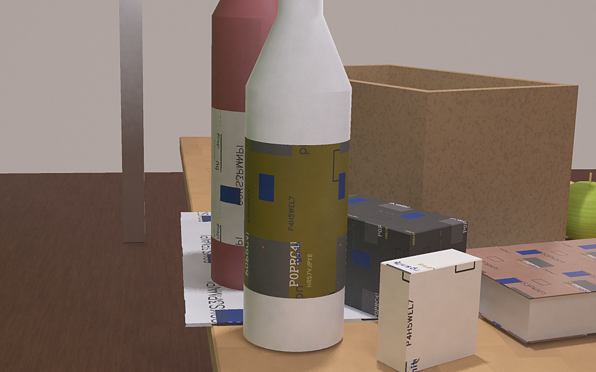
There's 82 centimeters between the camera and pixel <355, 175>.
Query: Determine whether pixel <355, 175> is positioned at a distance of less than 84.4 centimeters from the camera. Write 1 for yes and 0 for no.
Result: 1
